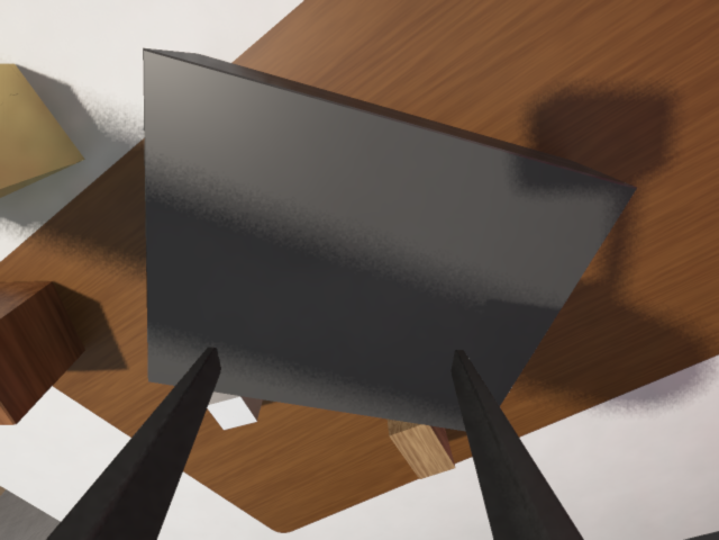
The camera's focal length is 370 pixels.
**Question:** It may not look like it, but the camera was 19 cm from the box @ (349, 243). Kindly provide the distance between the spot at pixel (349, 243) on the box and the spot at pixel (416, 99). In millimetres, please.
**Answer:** 98 mm

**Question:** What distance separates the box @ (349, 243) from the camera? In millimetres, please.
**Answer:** 190 mm

